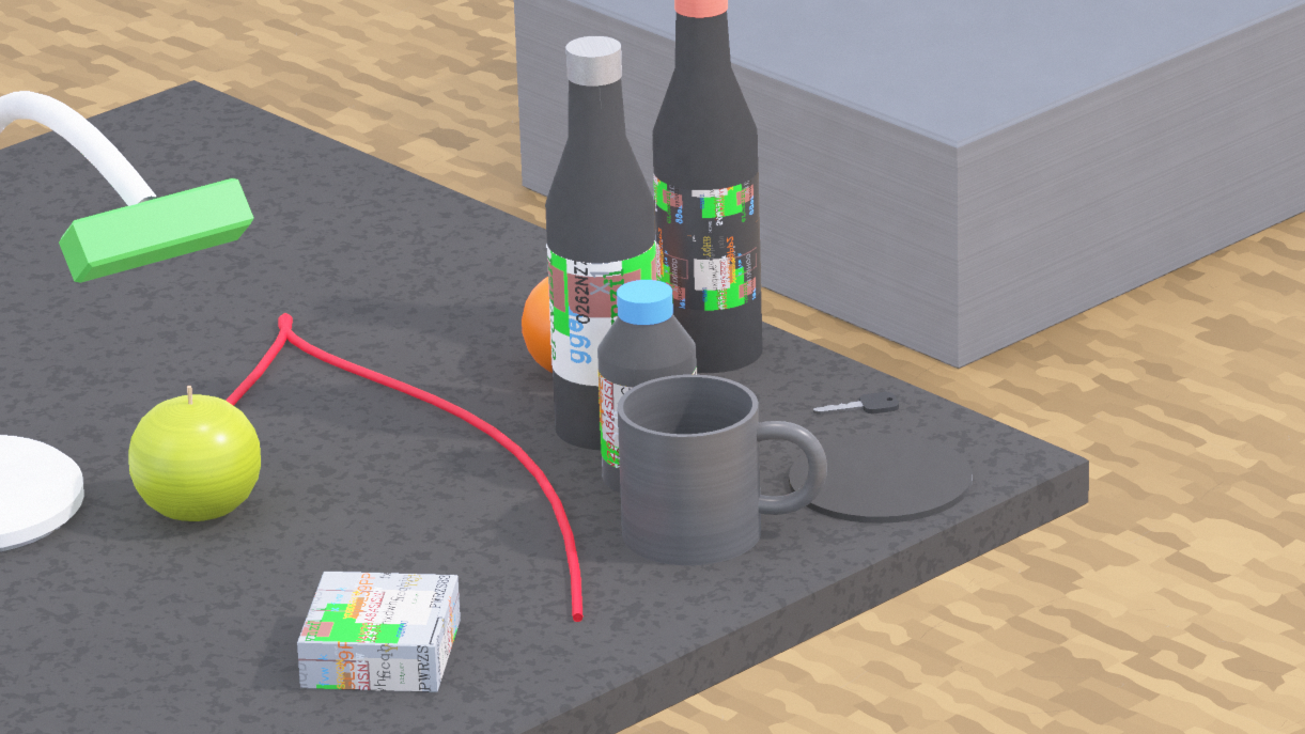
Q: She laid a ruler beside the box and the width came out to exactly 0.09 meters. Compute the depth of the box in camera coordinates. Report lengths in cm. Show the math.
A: Actual size ≈ 9.0 cm (given)
Edge pixels: (303, 629), (455, 634)
Size in pixels = √((455 − 303)² + (634 − 629)²) = 152 px
Focal length ≈ 5170 px
Depth = focal length × actual size / size in pixels = 5170 × 9.0 / 152 = 306.1 cm
